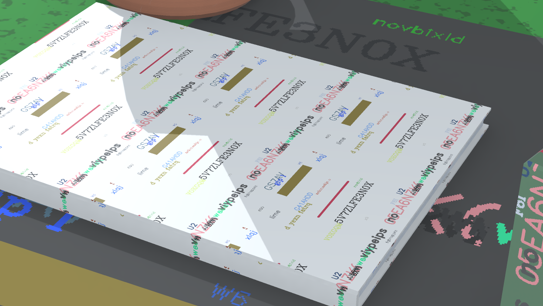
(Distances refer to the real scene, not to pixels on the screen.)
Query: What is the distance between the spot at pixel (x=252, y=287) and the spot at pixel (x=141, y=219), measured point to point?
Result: 1.8 inches
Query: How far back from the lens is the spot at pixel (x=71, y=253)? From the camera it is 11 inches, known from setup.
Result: 11 inches
